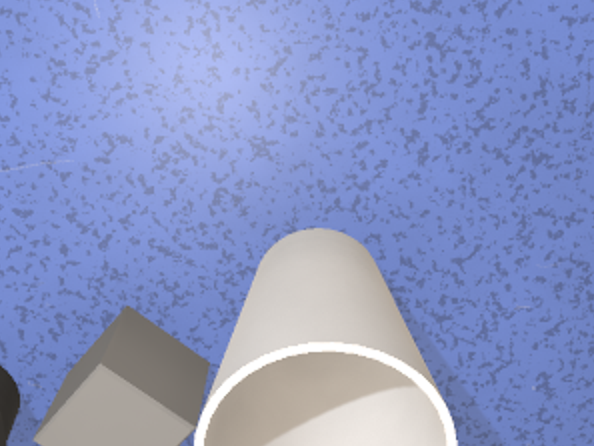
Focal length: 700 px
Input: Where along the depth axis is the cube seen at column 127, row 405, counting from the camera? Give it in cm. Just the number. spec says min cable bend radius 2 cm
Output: 29.9
